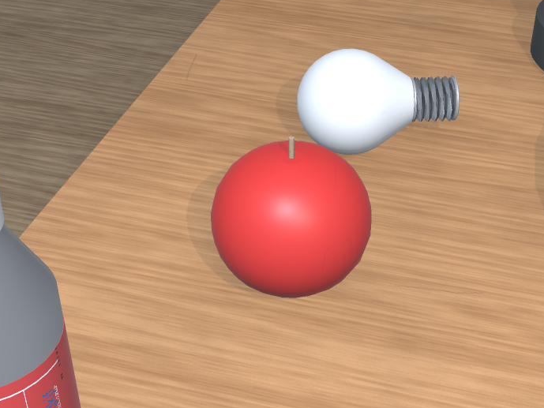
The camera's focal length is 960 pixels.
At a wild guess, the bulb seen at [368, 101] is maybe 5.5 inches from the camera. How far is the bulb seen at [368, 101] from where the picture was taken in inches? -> Around 20 inches
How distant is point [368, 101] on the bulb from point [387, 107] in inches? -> Around 0.5 inches
